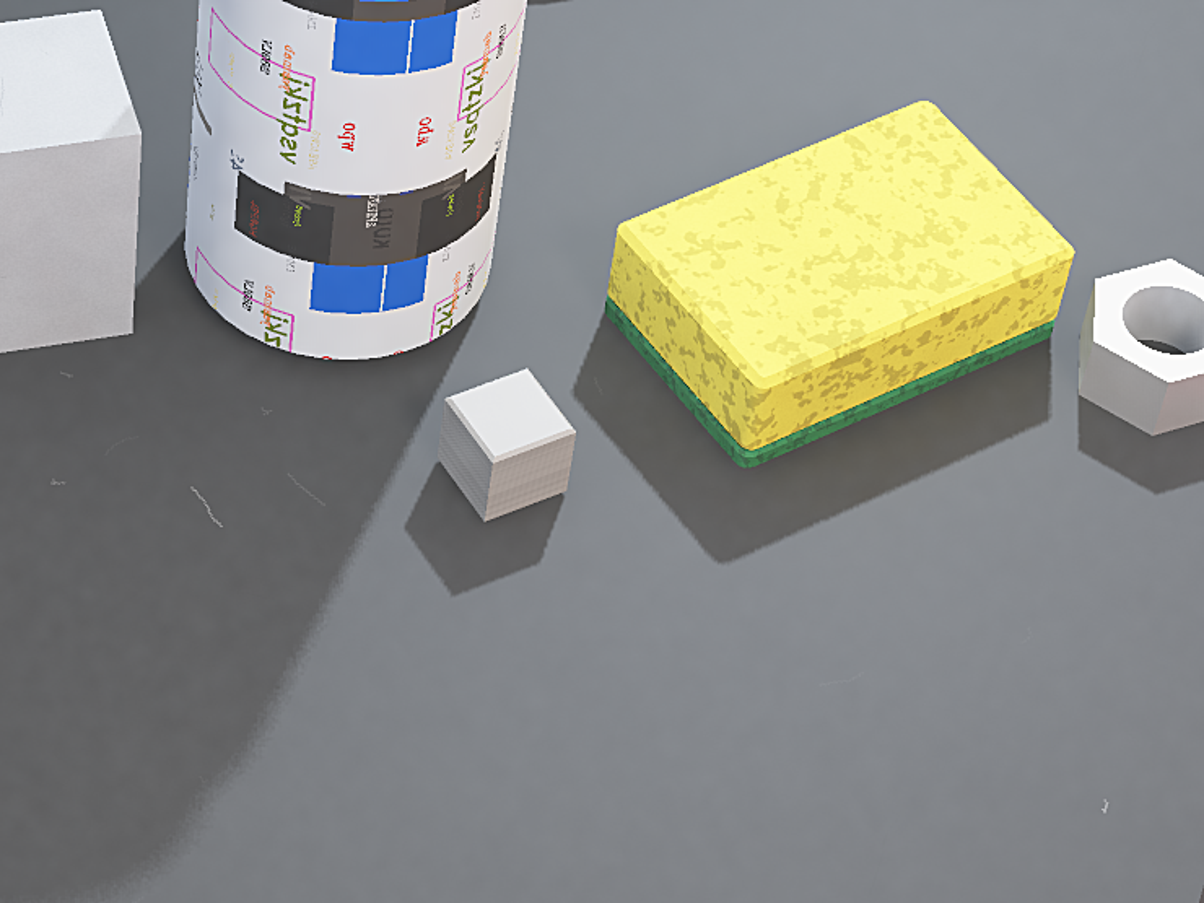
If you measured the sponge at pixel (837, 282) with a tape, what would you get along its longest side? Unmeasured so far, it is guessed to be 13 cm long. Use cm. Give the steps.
Distance from the camera ≈ 114.7 cm
Endpoints: (648, 362), (1024, 198)
Size in pixels = √((1024 − 648)² + (362 − 198)²) = 410 px
Focal length ≈ 4450 px
Physical size = distance from the camera × size in pixels ÷ focal length = 114.7 × 410 ÷ 4450 = 10.6 cm
